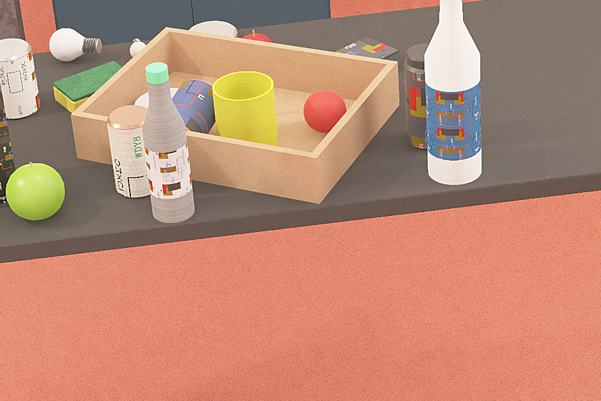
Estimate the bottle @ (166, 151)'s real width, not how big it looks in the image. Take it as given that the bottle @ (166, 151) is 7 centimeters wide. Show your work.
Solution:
Real size = 7.0 cm, as given
There's nothing to calculate: the width is 7.0 cm.
